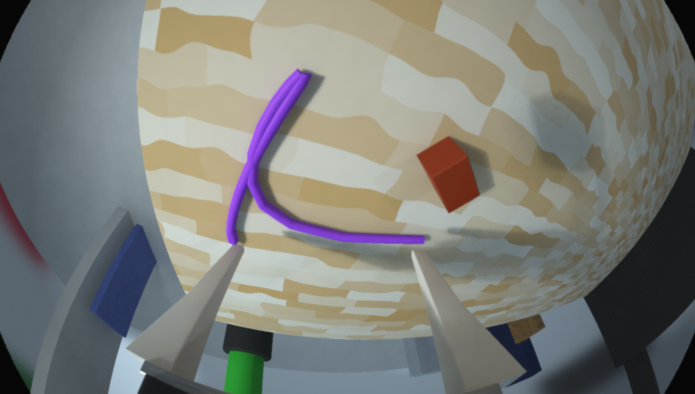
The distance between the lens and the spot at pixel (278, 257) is 17cm.
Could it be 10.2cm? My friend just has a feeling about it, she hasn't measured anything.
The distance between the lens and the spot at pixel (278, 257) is 17cm.
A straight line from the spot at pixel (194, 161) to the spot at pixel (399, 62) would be 12.3cm long.
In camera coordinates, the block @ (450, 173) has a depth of 10.4cm.
